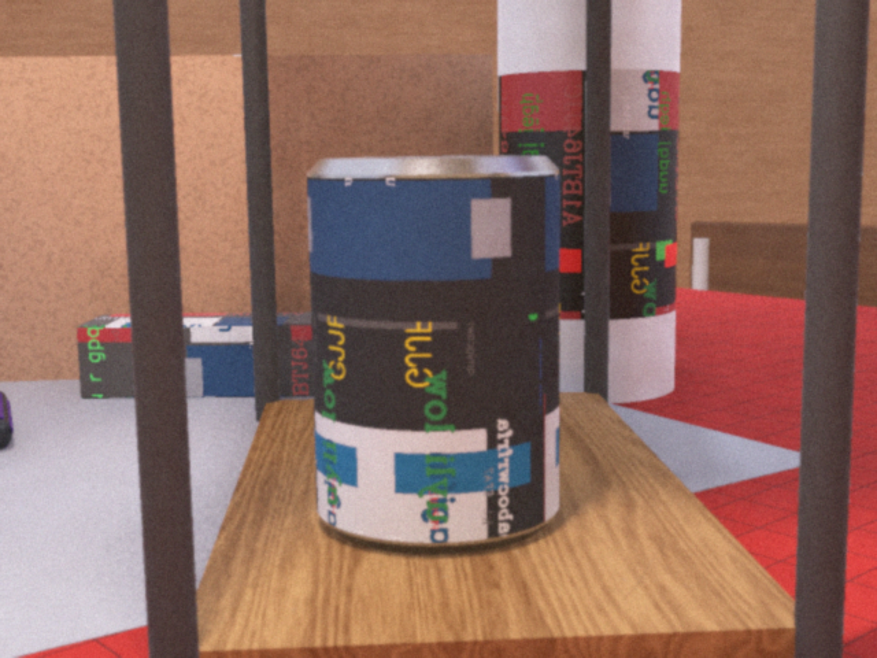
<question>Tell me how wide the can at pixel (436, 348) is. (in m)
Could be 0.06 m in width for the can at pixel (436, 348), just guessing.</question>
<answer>0.07</answer>
